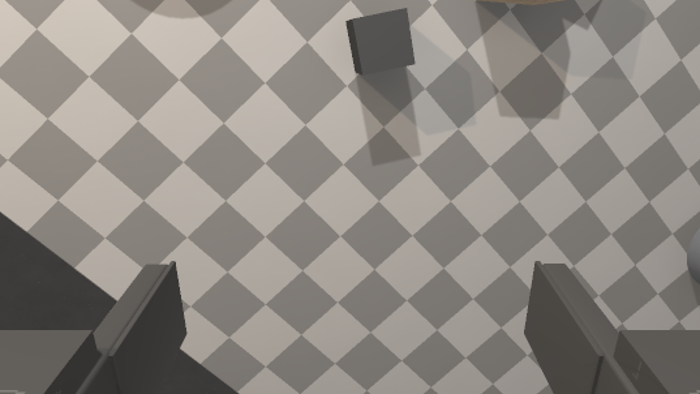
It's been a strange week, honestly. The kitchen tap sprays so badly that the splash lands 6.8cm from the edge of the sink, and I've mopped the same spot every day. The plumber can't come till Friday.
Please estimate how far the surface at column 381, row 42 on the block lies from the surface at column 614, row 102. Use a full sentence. The 3D distance between the surface at column 381, row 42 on the block and the surface at column 614, row 102 comes to 23.7cm.
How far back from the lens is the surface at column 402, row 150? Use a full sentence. The depth of the surface at column 402, row 150 is 42.8cm.
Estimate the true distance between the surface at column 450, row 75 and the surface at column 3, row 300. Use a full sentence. Taking depth into account, the surface at column 450, row 75 and the surface at column 3, row 300 are 117.5cm apart.
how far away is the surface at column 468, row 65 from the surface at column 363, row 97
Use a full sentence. From the surface at column 363, row 97 to the surface at column 468, row 65 it is 9.5cm.
